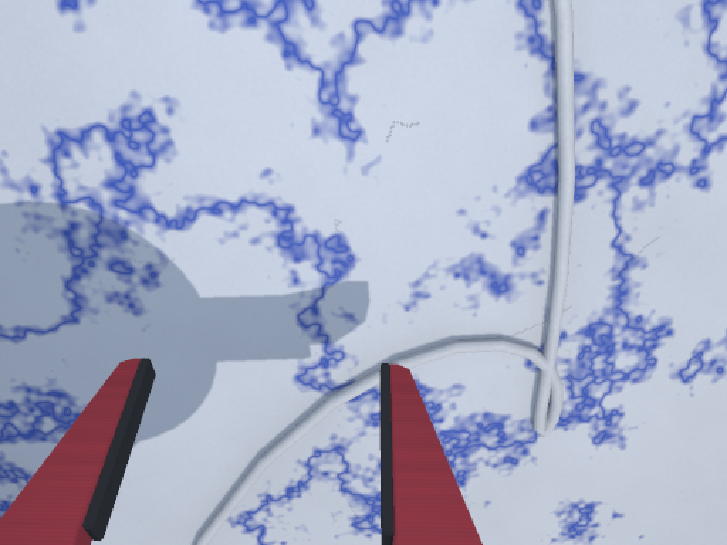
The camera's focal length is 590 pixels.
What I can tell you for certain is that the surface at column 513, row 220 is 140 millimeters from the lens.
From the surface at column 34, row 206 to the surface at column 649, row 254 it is 146 millimeters.
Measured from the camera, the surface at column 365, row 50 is 121 millimeters away.
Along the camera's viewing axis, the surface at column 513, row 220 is 140 millimeters out.
